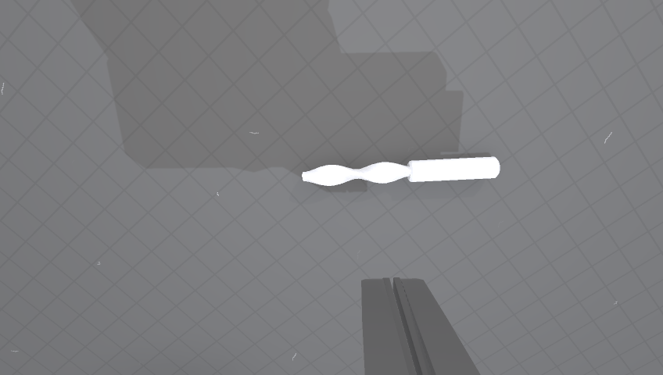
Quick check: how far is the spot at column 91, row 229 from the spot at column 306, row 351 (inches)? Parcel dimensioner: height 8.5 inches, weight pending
4.8

